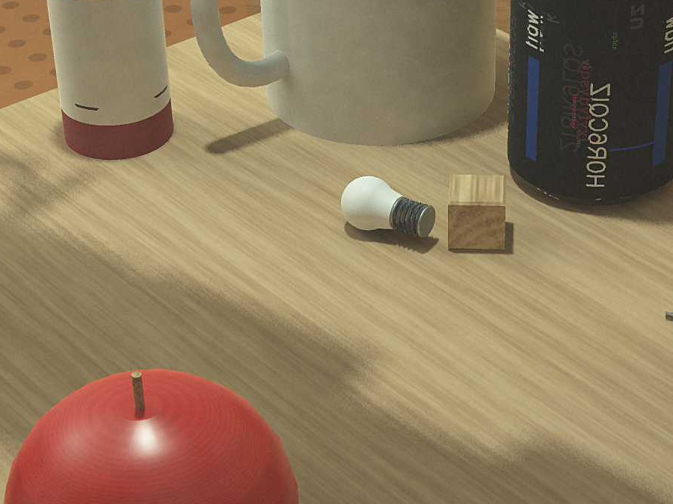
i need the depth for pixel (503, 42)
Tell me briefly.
784 millimetres, roughly.
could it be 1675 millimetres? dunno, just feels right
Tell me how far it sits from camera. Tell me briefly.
Roughly 784 millimetres from the viewpoint.
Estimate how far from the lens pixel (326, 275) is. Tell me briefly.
643 millimetres from the camera.
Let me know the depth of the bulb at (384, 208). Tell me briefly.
That's 652 millimetres.
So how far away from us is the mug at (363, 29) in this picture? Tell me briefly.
689 millimetres, roughly.
